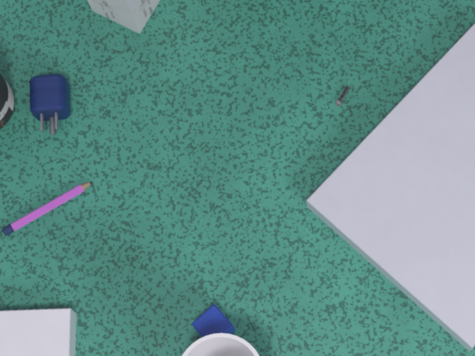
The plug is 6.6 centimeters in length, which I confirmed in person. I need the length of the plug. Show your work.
Actual size ≈ 6.6 cm (as stated)
Answer: 6.6 cm
